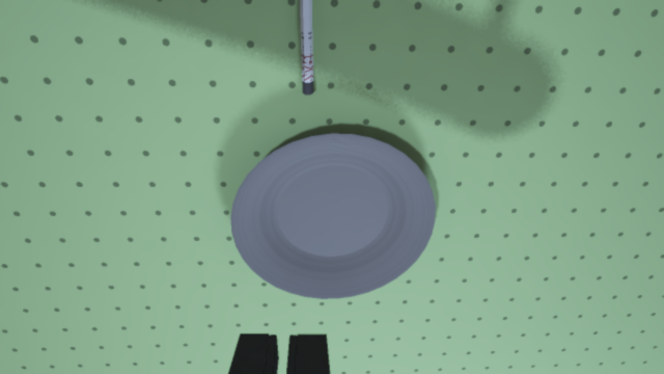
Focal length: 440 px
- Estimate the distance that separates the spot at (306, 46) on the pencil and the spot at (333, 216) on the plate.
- 0.162 metres
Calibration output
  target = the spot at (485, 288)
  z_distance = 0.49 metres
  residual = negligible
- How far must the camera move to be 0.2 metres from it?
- 0.29 metres
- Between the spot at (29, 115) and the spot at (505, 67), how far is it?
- 0.383 metres
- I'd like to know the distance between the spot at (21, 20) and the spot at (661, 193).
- 0.574 metres
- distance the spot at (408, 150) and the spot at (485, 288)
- 0.204 metres
